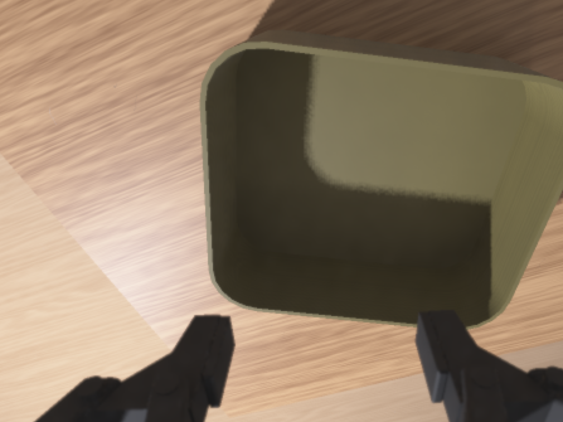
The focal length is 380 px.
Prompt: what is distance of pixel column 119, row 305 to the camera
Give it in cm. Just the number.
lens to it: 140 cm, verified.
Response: 140

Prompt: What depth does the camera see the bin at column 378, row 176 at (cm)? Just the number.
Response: 27.8

